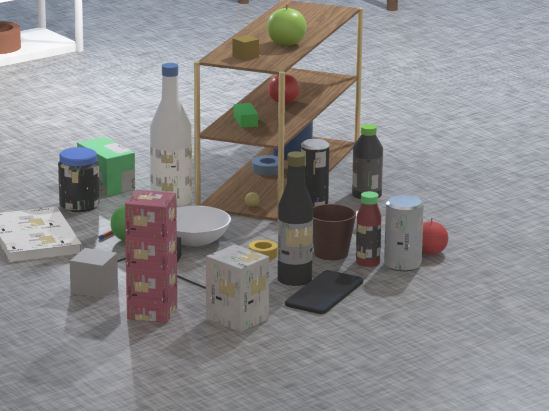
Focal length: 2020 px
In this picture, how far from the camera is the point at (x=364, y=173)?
Around 386 centimeters.
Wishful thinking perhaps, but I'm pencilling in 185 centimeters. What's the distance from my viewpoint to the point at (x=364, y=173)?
Its depth is about 386 centimeters.
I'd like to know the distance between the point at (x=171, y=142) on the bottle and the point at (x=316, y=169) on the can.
I get 29 centimeters.
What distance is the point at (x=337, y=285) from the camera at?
It's about 347 centimeters away.
